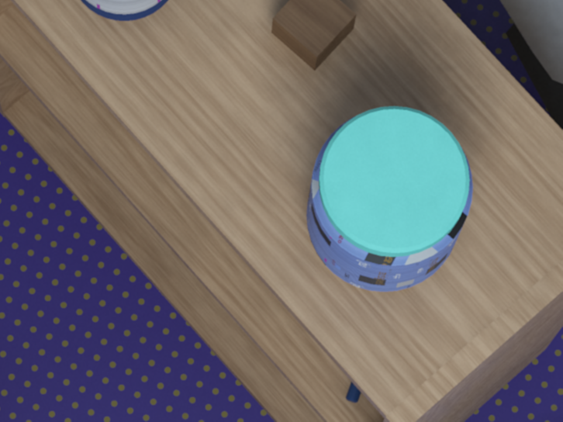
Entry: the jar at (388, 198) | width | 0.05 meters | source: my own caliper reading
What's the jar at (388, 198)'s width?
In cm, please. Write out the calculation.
True size = 5.0 cm (as stated)
Answer: 5.0 cm
